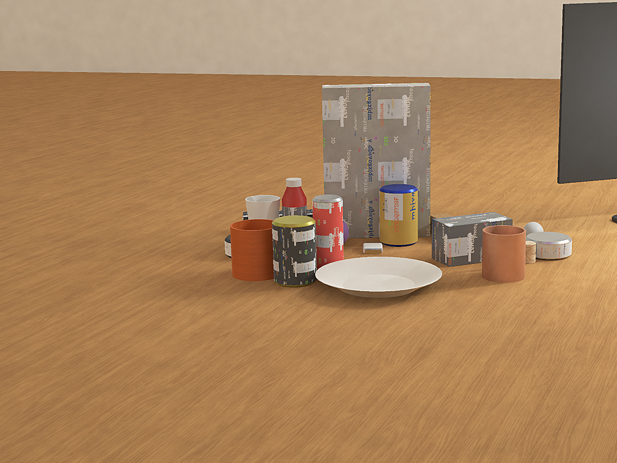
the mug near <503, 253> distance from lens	179 centimetres
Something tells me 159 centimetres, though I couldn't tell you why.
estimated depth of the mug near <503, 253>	179 centimetres
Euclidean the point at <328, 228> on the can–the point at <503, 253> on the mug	30 centimetres
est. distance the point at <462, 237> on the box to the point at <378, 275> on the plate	18 centimetres
